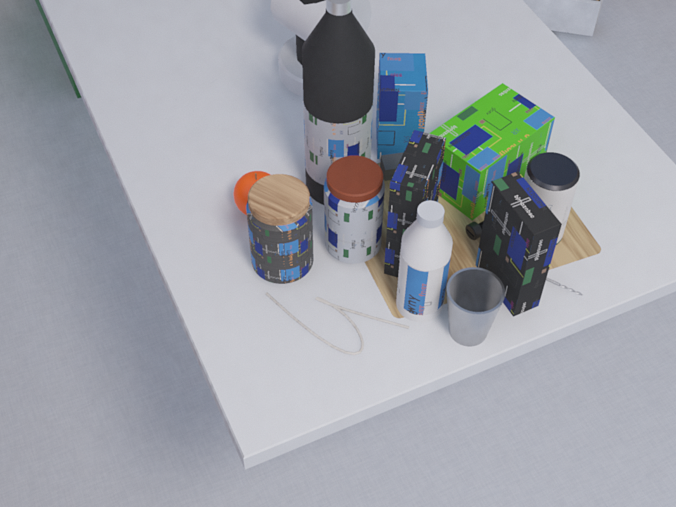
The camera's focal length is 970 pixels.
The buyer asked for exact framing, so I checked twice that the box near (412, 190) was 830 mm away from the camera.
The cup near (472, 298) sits 884 mm from the camera.
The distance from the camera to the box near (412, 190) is 830 mm.
